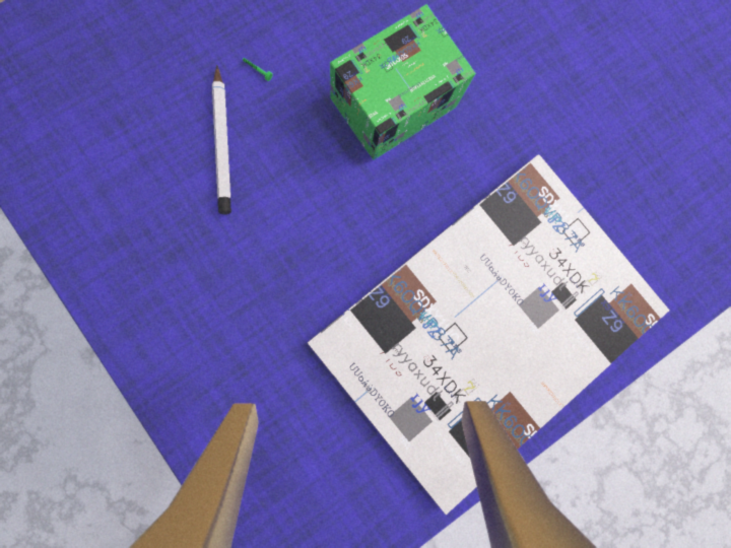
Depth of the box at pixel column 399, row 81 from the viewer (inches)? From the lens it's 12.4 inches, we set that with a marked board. The box at pixel column 399, row 81 sits 12.4 inches from the camera.
